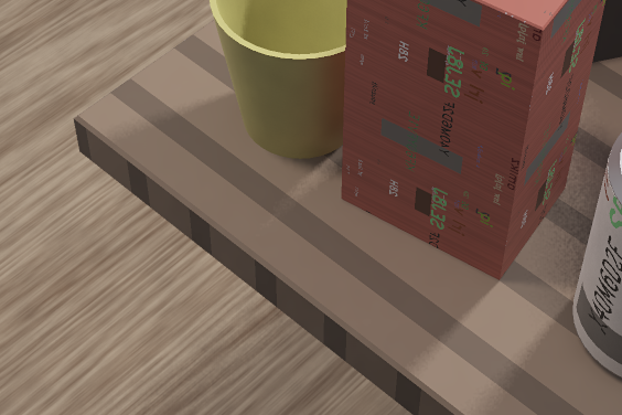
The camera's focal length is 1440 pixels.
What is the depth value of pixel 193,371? 136 cm.
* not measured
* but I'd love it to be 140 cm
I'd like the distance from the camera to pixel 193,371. 136 cm.
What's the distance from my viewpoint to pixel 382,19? 59.4 cm.
